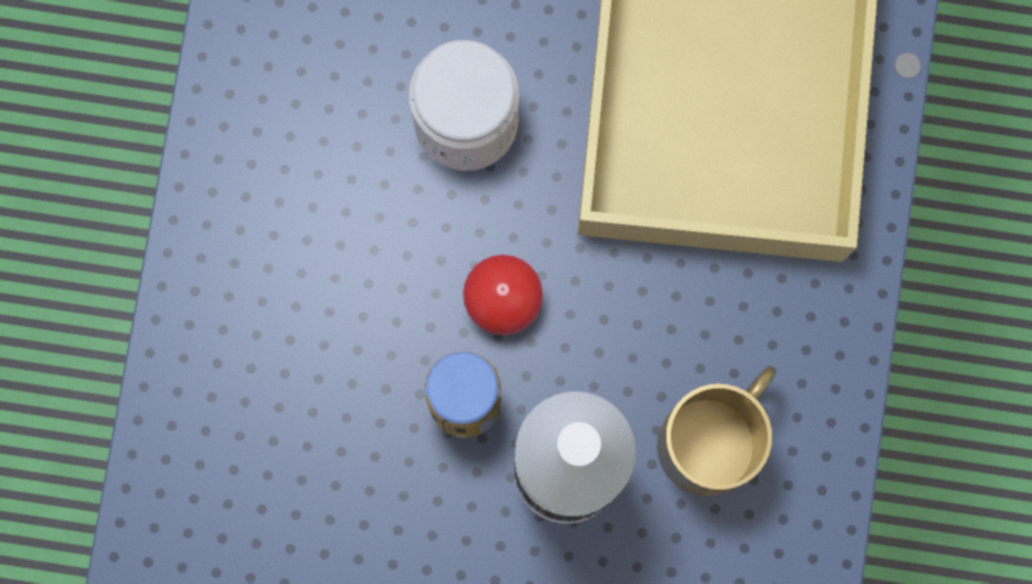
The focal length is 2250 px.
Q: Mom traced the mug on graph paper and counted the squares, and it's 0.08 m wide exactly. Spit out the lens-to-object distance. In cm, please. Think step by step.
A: Physical span: about 8.0 cm, as given
Opposite edges: (659, 456), (768, 422)
Span in pixels = sqrt((768 - 659)^2 + (456 - 422)^2) = 114 px
Distance from the camera = focal length * physical span / span in pixels = 2250 * 8.0 / 114 = 157.9 cm
